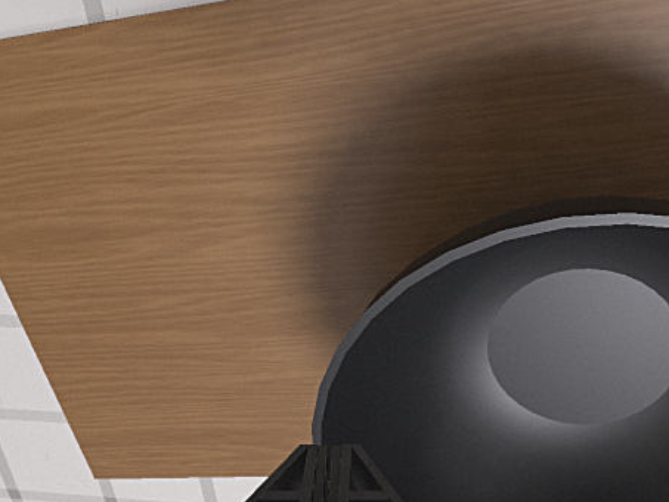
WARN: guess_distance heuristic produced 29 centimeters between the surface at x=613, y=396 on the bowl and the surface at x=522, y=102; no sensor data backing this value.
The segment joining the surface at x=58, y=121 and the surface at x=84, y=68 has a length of 2.6 centimeters.
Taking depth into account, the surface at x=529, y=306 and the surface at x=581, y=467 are 7.7 centimeters apart.
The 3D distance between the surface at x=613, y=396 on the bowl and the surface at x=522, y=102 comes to 12.5 centimeters.
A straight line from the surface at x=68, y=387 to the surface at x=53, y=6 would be 17.6 centimeters long.
